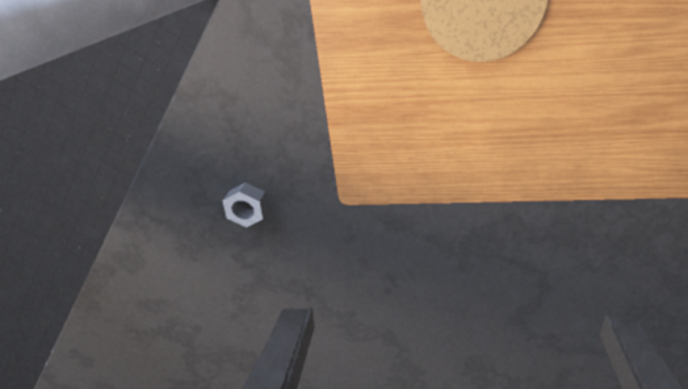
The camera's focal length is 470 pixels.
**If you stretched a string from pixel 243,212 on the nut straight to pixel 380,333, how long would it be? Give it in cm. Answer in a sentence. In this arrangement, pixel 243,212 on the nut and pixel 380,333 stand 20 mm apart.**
I think there's been a mix-up: it looks like 20 cm, not 20 mm.

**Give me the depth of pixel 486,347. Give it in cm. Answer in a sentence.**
The depth is 50 cm.

